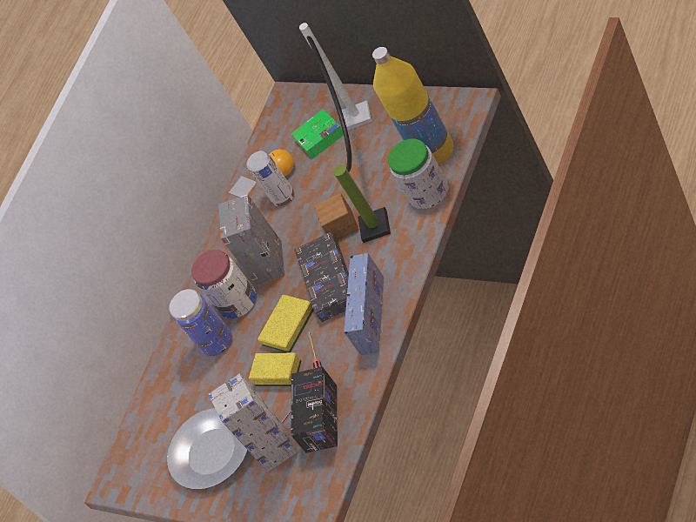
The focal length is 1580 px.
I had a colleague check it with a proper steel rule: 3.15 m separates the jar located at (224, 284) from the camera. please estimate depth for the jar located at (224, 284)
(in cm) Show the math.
Distance from the camera = 315.0 cm (your figure)
No estimate is needed, so the answer is 315.0 cm.
